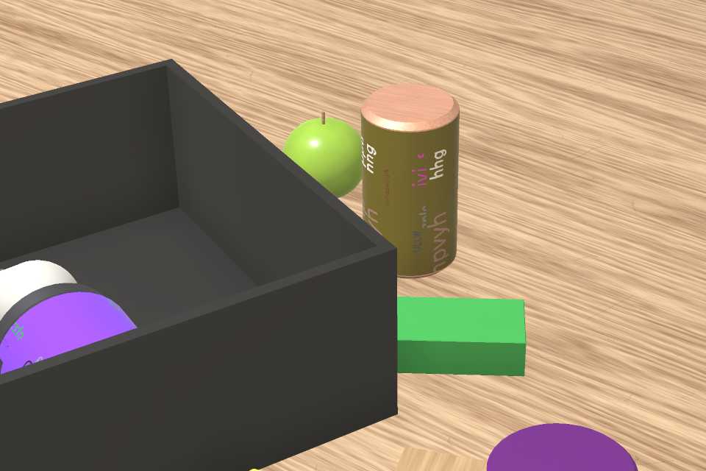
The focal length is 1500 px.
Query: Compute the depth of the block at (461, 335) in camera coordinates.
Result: I'd say 0.94 metres.
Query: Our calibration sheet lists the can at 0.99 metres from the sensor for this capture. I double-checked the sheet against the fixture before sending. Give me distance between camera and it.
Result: 0.99 metres from the camera.
